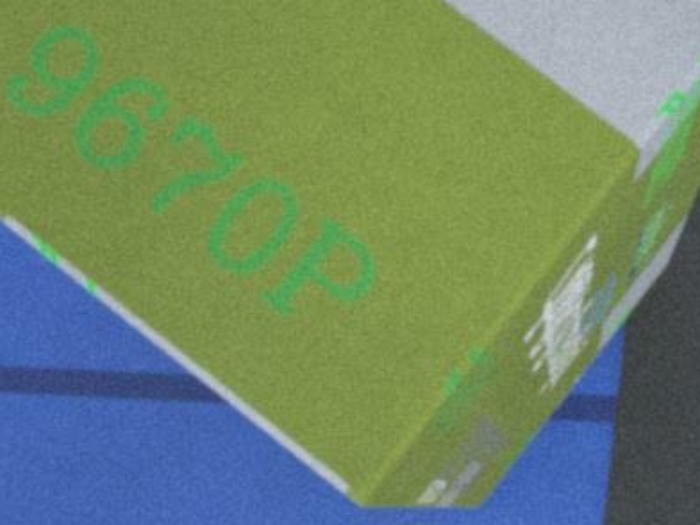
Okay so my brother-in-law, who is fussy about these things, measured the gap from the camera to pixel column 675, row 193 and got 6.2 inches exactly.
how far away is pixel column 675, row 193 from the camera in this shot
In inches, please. 6.2 inches.
